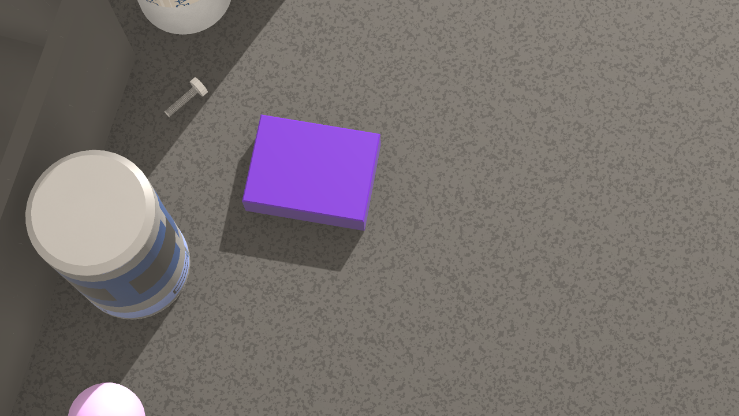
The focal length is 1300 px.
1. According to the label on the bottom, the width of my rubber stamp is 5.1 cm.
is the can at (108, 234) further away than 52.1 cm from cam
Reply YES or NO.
YES
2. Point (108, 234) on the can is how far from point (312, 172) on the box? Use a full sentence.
The vector from point (312, 172) on the box to point (108, 234) on the can has a length of 15.2 cm.
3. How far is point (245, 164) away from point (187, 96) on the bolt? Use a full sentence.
The 3D distance between point (187, 96) on the bolt and point (245, 164) comes to 5.5 cm.
